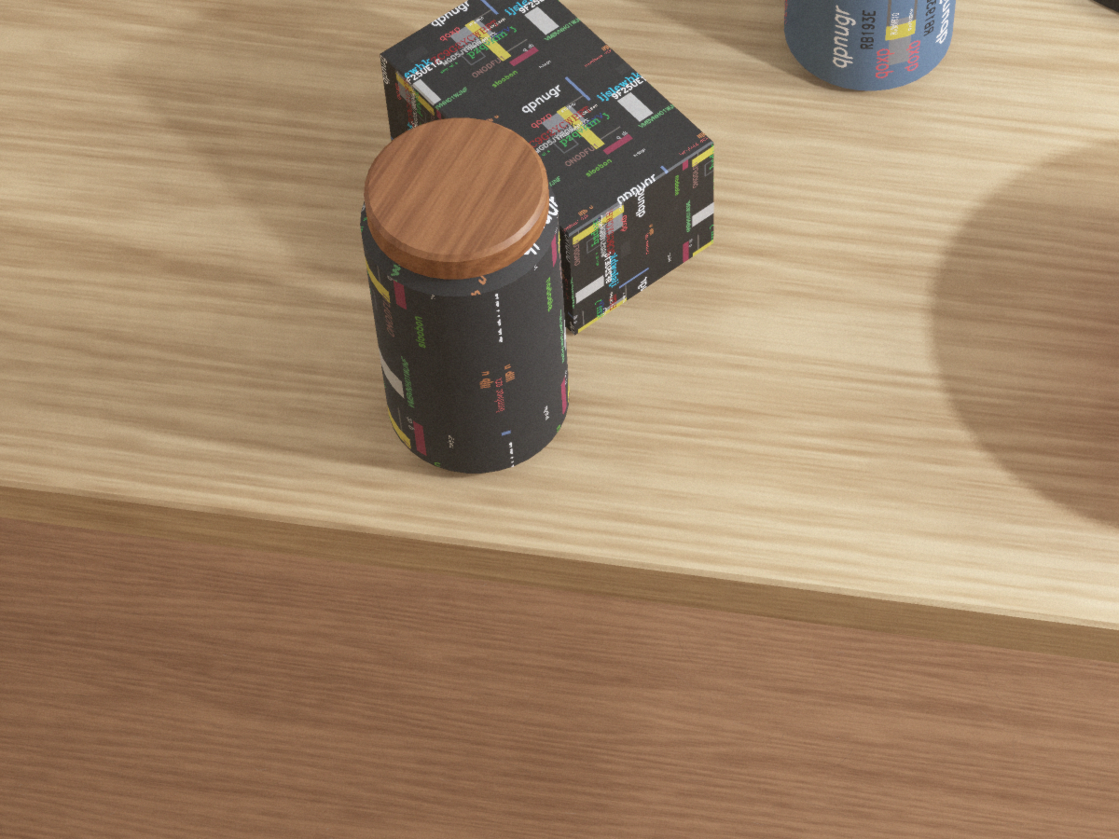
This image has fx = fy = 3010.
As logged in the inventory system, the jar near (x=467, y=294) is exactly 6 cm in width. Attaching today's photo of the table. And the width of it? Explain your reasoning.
Real span ≈ 6.0 cm, as given
Answer: 6.0 cm
